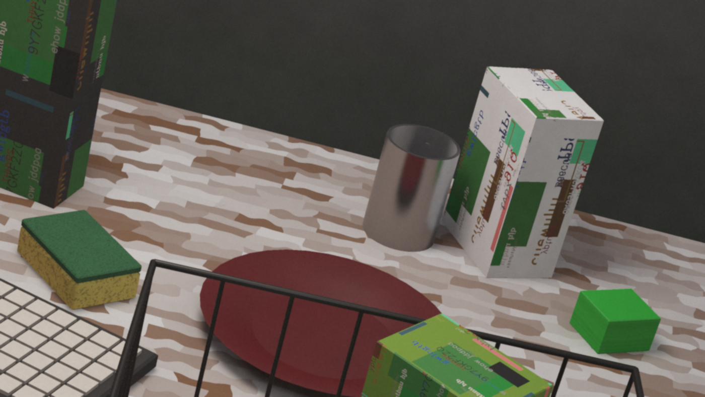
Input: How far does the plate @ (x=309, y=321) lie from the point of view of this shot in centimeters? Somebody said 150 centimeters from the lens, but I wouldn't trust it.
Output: 133
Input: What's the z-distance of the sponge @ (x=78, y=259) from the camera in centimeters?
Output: 128
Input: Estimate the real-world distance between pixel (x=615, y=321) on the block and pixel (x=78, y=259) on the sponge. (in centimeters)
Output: 44
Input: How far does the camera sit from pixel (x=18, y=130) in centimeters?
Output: 139
